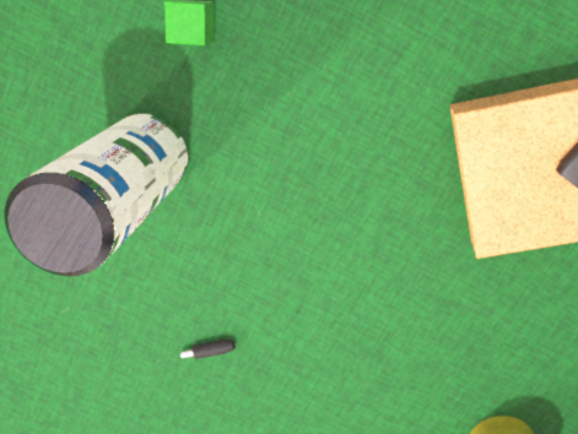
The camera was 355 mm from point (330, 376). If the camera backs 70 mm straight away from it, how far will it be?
425 mm

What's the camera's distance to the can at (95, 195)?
226 mm

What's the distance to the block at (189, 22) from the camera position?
280 mm

